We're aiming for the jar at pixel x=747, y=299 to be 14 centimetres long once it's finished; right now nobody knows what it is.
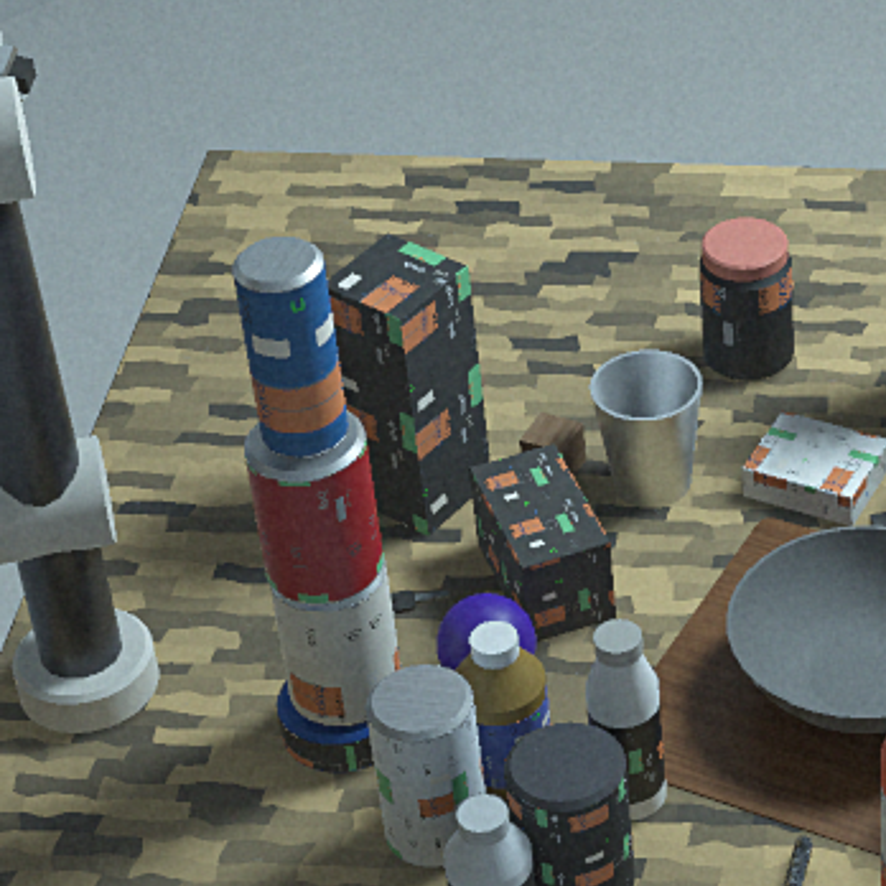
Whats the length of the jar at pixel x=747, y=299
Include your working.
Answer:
Distance ≈ 222.4 cm
Opposite edges: (742, 220), (750, 380)
Size in the image = √((750 - 742)² + (380 - 220)²) = 160 px
Focal length ≈ 2950 px
True size = distance × size in the image / focal length = 222.4 × 160 / 2950 = 12.1 cm
